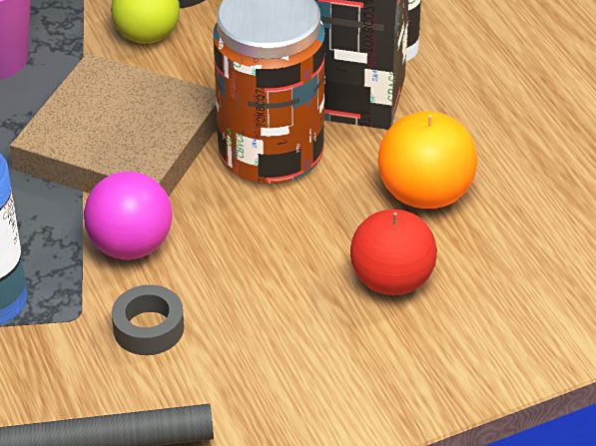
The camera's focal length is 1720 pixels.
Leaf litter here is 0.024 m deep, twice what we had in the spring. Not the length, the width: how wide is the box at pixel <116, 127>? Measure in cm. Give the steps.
Depth ≈ 139.2 cm
Edge pixels: (40, 109), (197, 154)
Size in pixels = √((197 - 40)² + (154 - 109)²) = 163 px
Actual size = depth × size in pixels / focal length = 139.2 × 163 / 1720 = 13.2 cm
